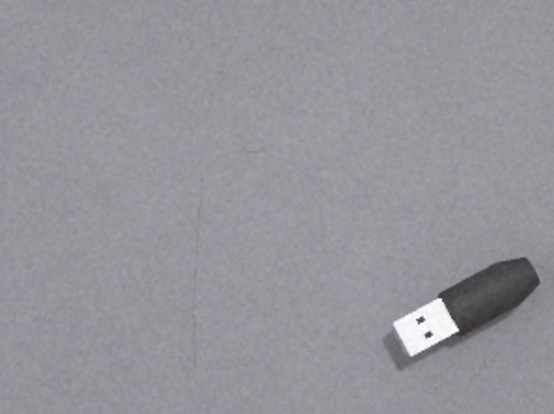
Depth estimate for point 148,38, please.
8.8 in
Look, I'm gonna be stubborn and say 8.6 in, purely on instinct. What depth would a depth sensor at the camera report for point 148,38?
8.8 in
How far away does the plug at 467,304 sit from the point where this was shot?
7.4 in
